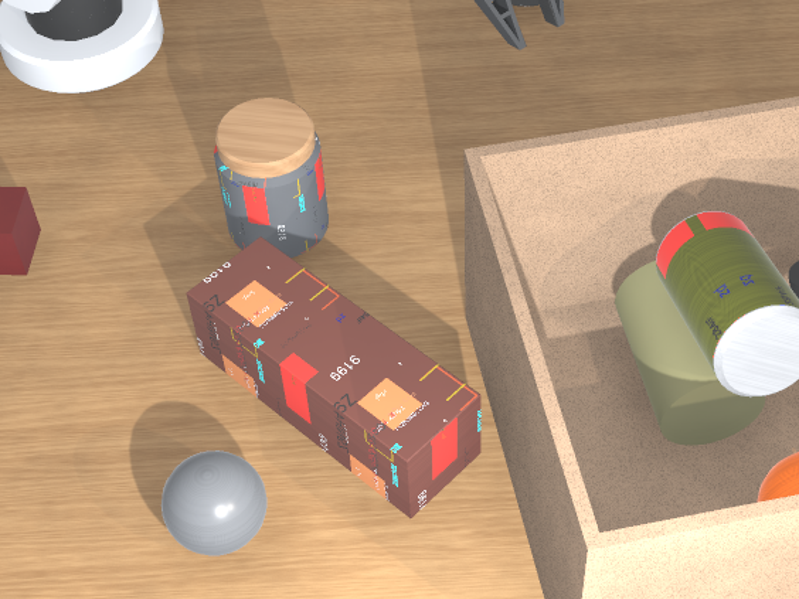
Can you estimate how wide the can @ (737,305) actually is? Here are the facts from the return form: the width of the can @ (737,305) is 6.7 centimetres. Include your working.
Real span ≈ 6.7 cm (given)
Answer: 6.7 cm
